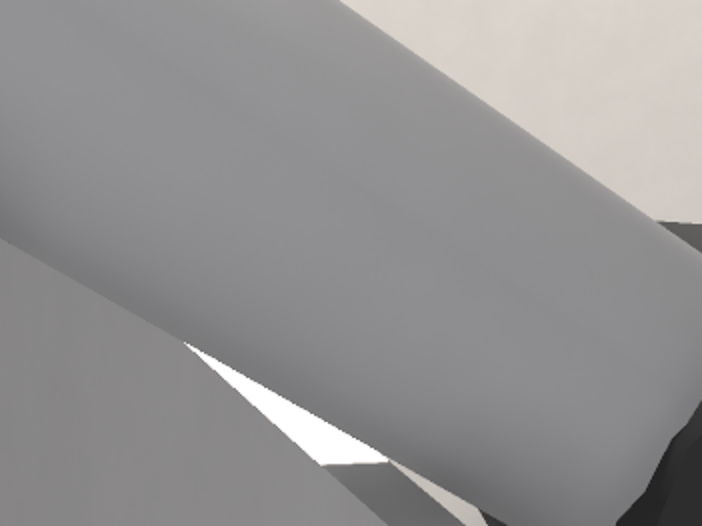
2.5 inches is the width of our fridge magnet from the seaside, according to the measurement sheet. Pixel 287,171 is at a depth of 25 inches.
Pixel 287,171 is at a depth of 25 inches.
